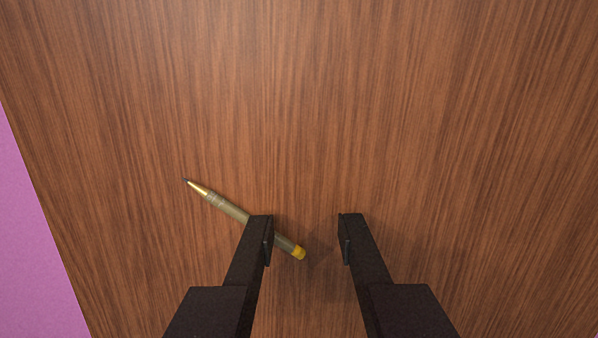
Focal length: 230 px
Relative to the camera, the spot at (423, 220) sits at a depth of 5.9 inches.
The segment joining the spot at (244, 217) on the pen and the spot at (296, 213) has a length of 1.3 inches.
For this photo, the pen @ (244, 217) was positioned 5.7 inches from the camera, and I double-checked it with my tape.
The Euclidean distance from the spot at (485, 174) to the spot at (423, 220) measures 1.7 inches.
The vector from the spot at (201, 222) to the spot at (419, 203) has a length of 5.6 inches.
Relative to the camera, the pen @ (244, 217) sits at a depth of 5.7 inches.
